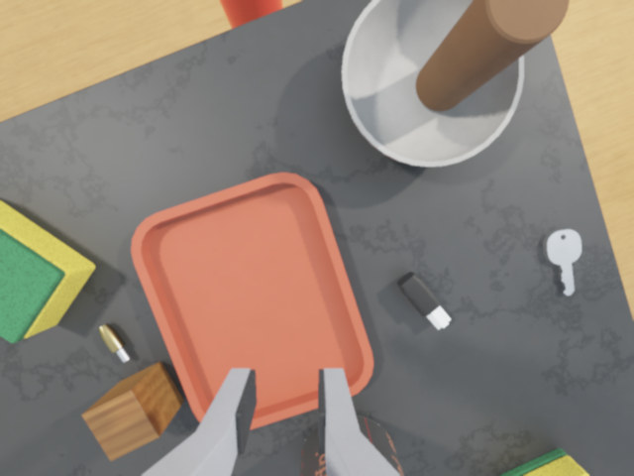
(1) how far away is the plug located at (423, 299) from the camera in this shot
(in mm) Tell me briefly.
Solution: Approximately 200 mm.
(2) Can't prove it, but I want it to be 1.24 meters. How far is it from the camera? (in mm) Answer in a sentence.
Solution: It's roughly 200 mm from the lens.
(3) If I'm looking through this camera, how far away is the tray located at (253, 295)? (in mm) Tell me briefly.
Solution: Approximately 209 mm.
